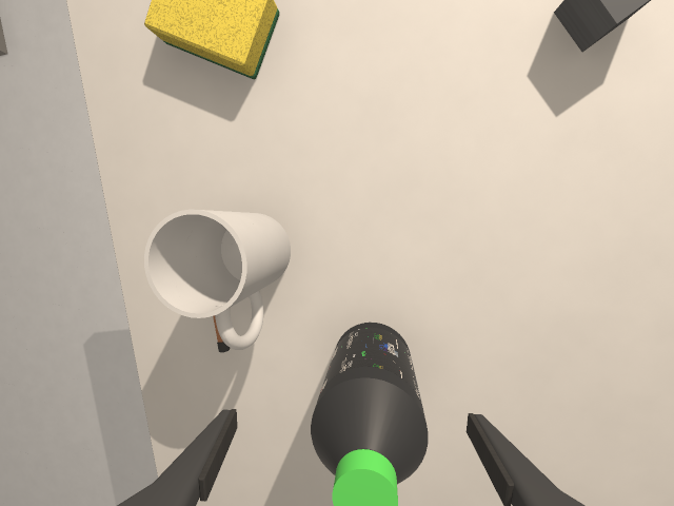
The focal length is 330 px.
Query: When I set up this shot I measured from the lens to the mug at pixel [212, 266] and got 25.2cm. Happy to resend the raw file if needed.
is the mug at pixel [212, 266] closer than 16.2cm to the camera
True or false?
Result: False.
